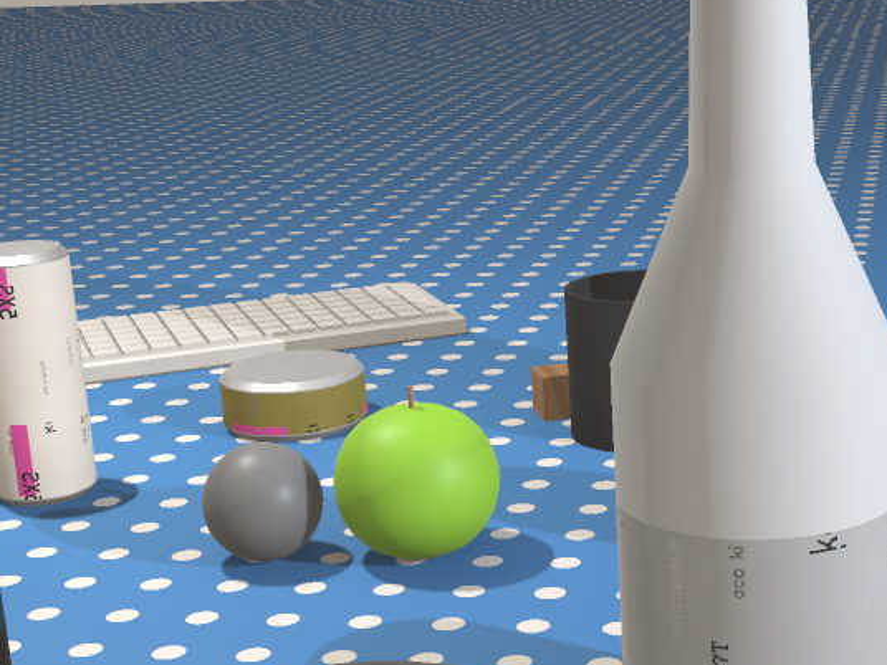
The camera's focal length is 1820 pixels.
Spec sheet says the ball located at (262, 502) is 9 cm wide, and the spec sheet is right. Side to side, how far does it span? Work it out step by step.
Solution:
Physical size: about 9.0 cm (as stated)
There's nothing to calculate: the width is 9.0 cm.
